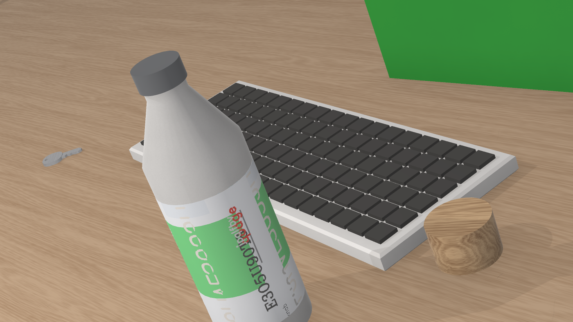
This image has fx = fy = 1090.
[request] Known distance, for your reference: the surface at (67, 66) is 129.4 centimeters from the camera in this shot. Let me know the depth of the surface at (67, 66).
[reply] 129.4 centimeters
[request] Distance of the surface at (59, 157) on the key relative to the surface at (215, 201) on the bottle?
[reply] 45.8 centimeters
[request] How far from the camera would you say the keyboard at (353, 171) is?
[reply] 80.7 centimeters
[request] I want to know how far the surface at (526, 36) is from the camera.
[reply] 83.5 centimeters
